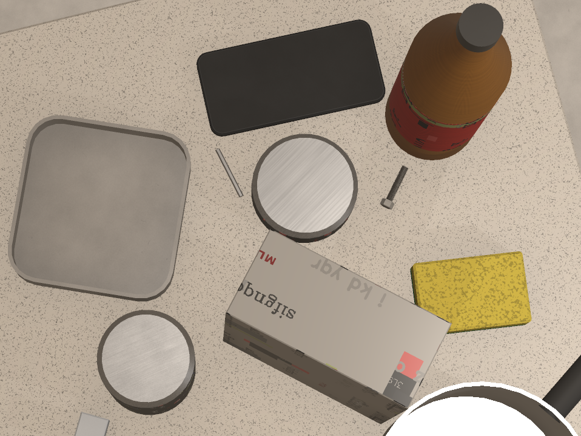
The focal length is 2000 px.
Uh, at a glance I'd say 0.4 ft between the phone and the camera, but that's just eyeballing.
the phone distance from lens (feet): 5.4
